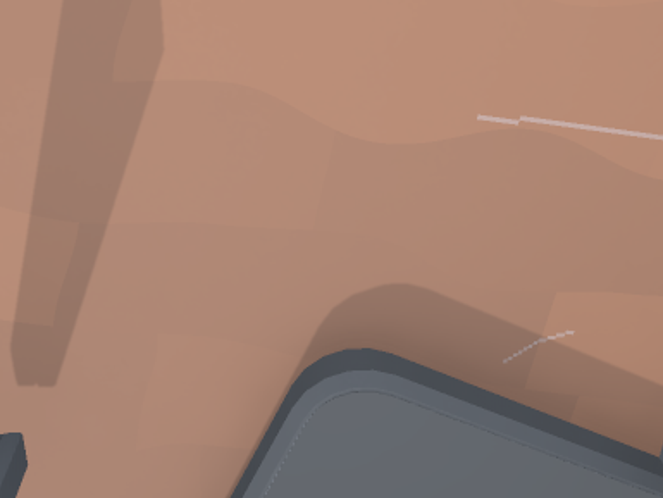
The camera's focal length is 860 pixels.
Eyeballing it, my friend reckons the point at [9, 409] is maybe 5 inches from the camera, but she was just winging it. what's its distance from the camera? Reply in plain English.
It's 4.4 inches away.
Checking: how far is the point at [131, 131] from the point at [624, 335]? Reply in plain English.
Close to 2.6 inches.
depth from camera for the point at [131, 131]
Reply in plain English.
3.8 inches or so.
